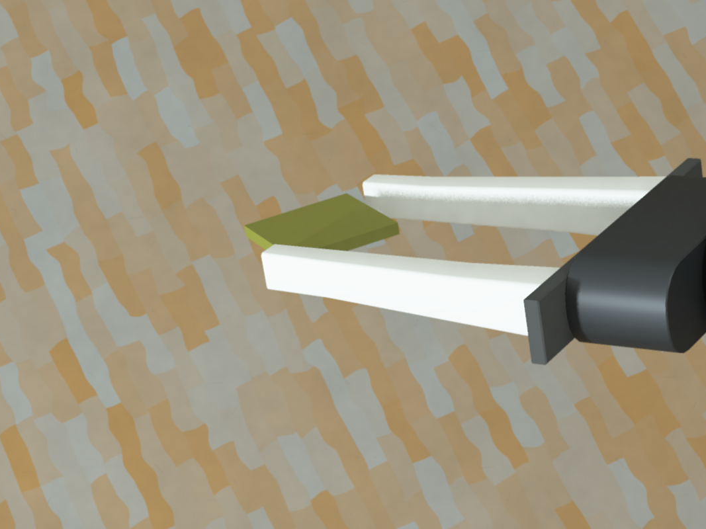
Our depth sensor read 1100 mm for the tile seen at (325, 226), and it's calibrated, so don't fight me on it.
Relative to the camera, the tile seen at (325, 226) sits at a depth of 1100 mm.
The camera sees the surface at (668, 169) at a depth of 2503 mm.
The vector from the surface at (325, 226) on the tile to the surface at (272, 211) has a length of 1432 mm.
